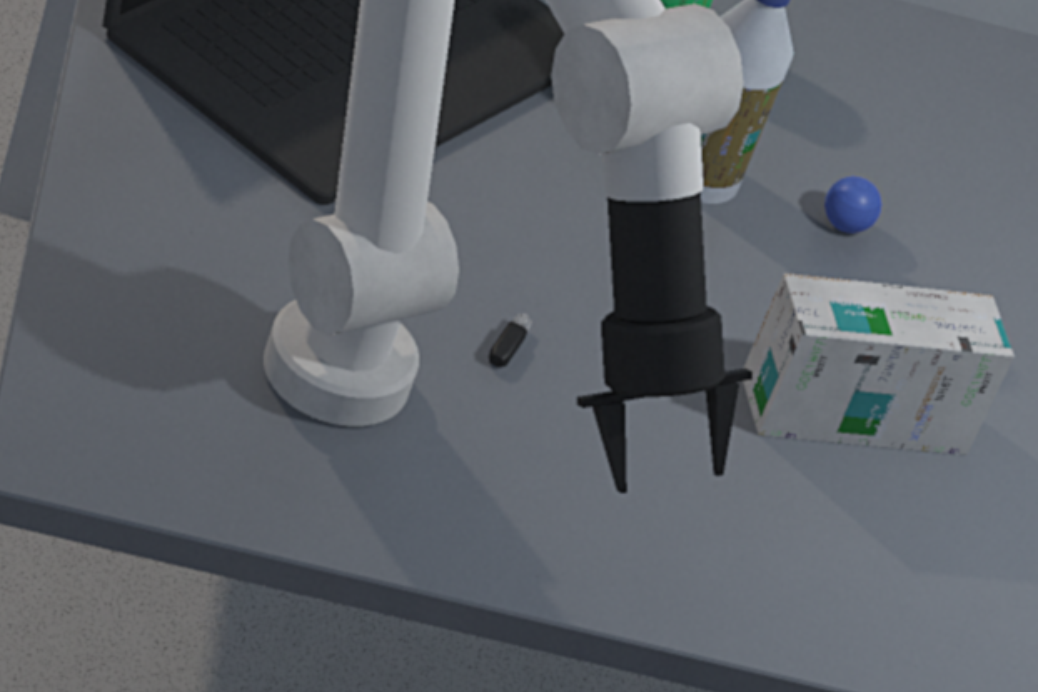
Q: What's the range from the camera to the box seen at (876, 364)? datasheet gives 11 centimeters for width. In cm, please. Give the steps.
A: Actual size = 11.0 cm (given)
Edge pixels: (870, 445), (887, 285)
Size in the image = √((887 - 870)² + (445 - 285)²) = 161 px
Focal length ≈ 4260 px
Distance = focal length × actual size / size in the image = 4260 × 11.0 / 161 = 291.1 cm
